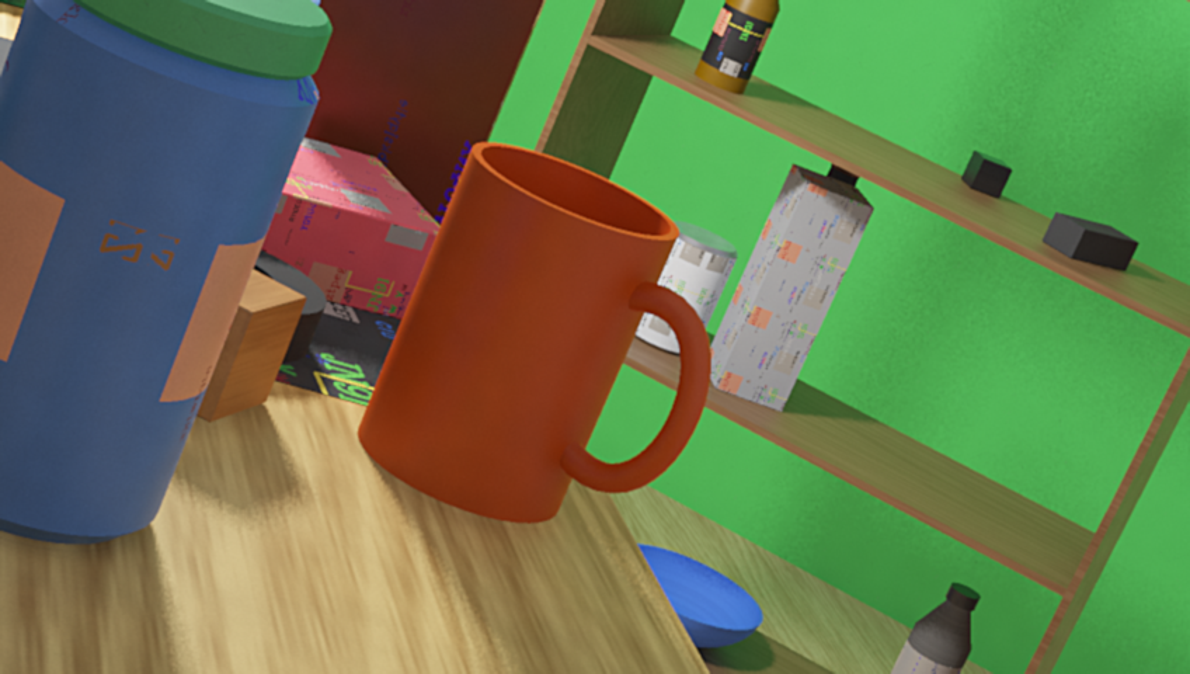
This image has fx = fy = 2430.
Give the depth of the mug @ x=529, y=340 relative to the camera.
77 cm

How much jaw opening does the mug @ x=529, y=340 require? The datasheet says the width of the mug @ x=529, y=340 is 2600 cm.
2600 cm can't be right. It looks like about 10 cm.

